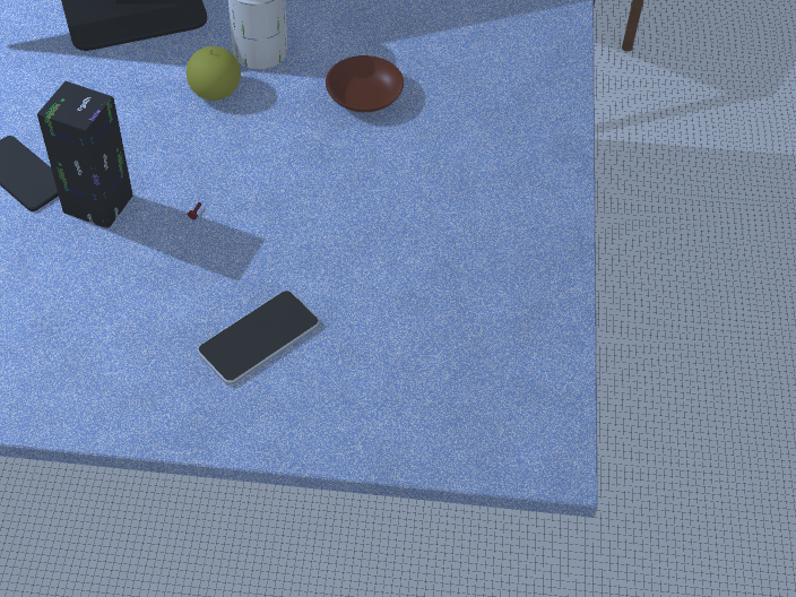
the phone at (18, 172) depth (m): 1.82
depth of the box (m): 1.65
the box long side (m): 0.21
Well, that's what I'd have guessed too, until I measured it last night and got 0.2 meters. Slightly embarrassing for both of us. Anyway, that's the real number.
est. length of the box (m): 0.2
